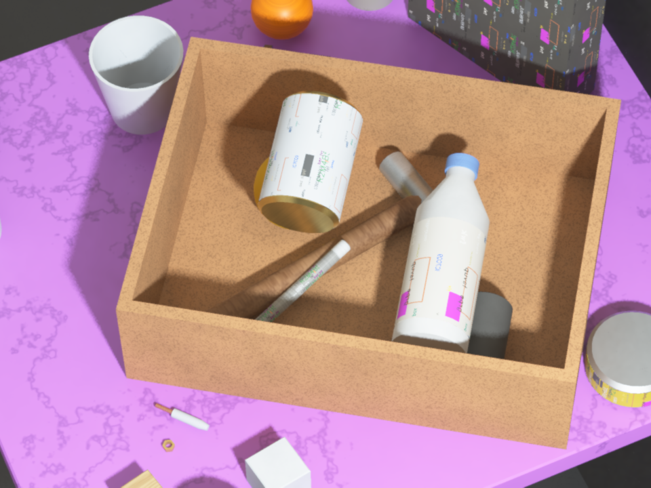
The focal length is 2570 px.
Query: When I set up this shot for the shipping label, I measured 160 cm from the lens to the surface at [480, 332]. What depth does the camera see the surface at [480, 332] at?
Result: 160 cm
